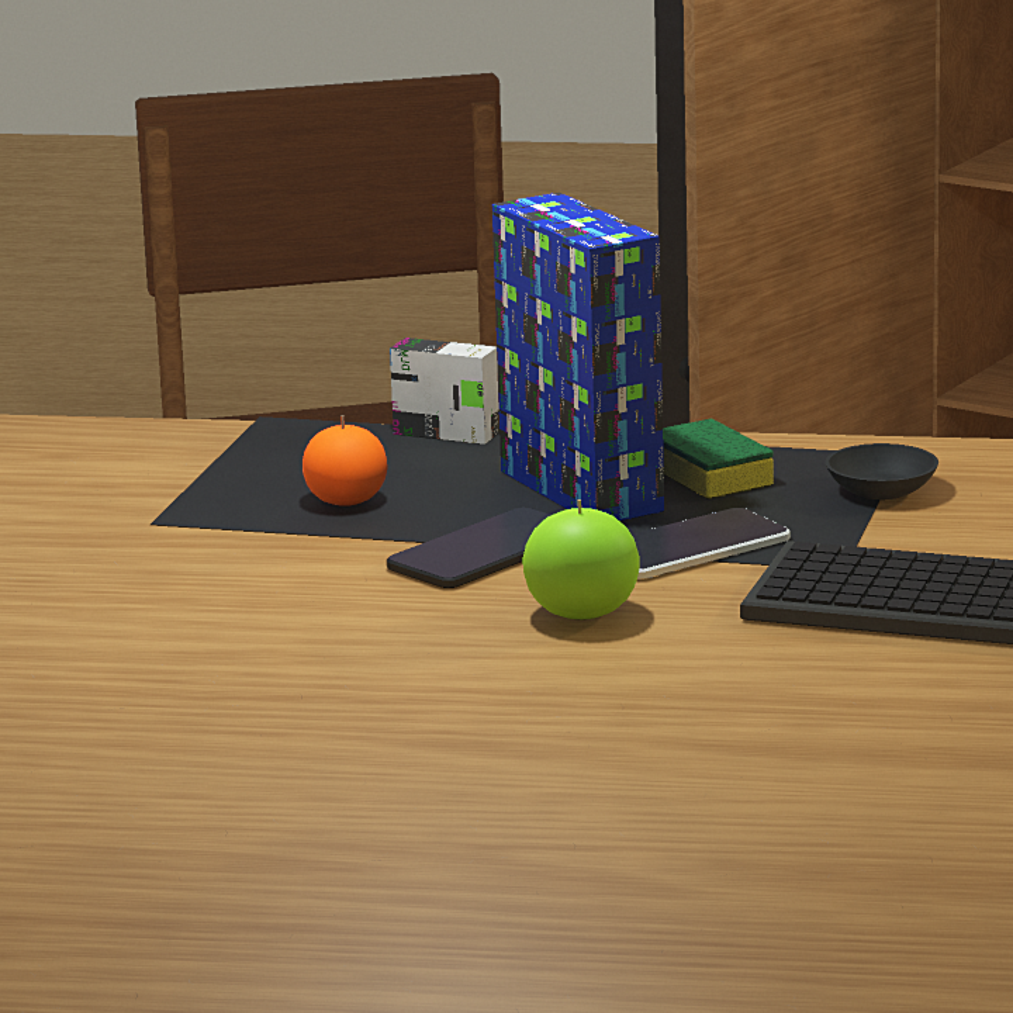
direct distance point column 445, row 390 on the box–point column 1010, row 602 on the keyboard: 2 feet
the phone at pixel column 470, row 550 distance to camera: 9.2 feet
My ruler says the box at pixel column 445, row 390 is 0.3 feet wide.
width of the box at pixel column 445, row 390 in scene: 0.3 feet
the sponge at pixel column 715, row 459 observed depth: 10 feet
